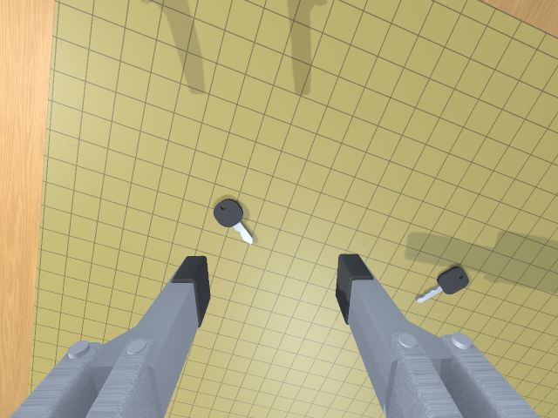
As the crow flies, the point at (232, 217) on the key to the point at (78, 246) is 14 centimetres.
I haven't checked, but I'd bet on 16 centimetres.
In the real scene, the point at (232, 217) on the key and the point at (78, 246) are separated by 14 centimetres, point to point.
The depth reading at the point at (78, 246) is 22 centimetres.
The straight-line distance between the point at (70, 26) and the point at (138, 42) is 4 centimetres.
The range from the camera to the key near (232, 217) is 21 centimetres.
